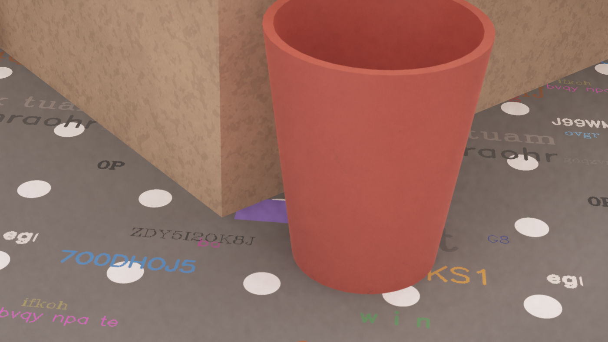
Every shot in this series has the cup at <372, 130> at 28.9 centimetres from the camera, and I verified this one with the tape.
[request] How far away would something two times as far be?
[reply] 57.8 centimetres
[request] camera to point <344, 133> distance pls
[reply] 29.1 centimetres
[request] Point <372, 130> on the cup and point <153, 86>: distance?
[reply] 10.8 centimetres
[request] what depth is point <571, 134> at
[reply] 41.5 centimetres
